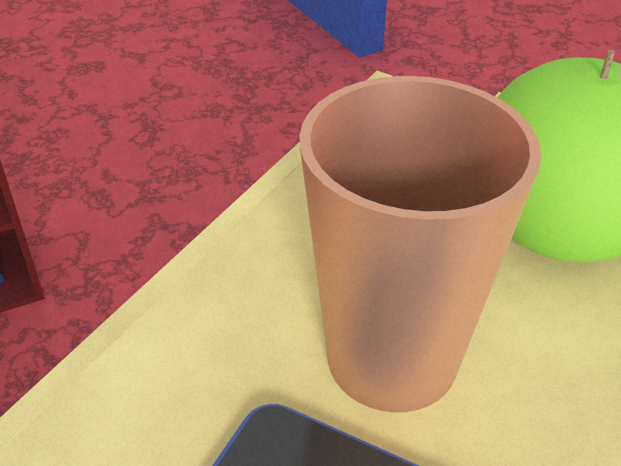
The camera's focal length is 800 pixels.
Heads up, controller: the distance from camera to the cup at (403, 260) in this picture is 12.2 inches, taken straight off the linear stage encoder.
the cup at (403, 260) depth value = 12.2 inches
